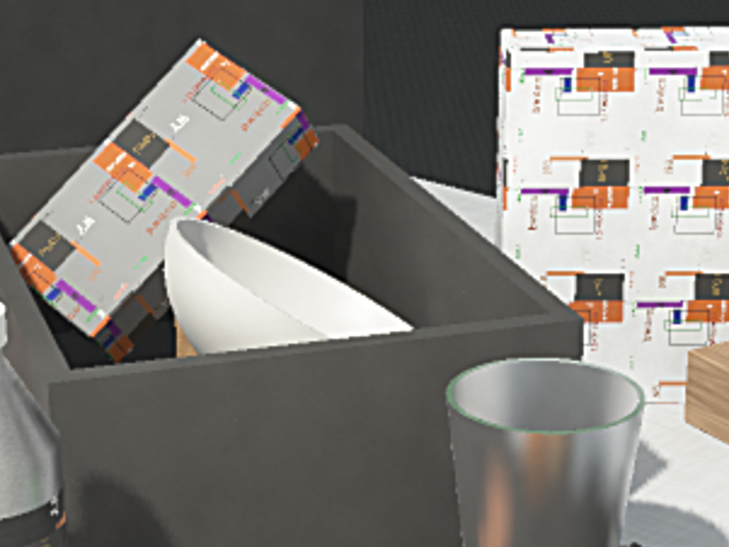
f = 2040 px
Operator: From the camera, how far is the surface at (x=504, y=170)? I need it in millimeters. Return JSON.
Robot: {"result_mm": 1145}
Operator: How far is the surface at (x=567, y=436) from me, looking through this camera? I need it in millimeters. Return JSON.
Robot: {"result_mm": 865}
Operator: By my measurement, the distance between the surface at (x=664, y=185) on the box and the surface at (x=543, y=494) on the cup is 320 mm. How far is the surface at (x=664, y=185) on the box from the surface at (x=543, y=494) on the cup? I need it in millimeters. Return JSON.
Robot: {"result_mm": 320}
